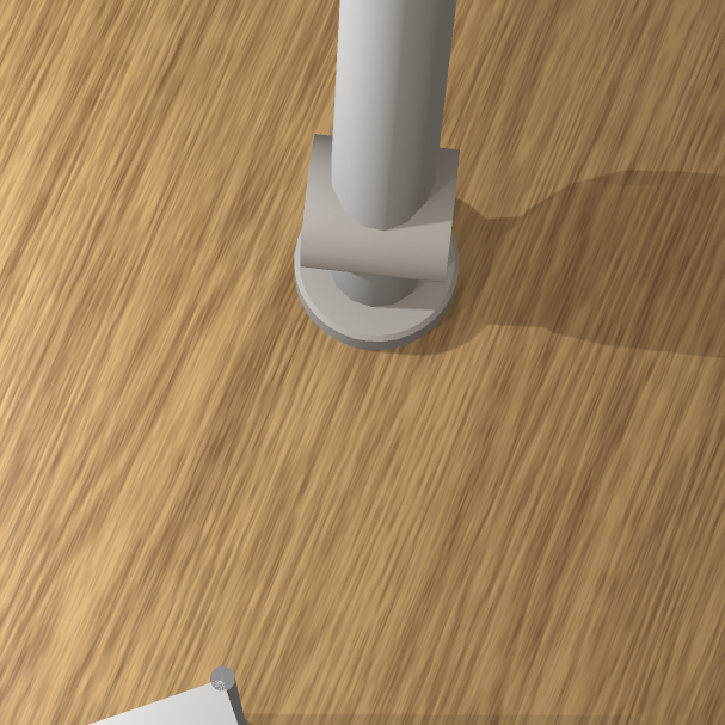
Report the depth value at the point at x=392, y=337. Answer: Roughly 2.21 metres
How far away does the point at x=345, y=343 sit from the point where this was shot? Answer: Roughly 2.24 metres
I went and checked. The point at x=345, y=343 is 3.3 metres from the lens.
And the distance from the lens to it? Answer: 3.3 metres
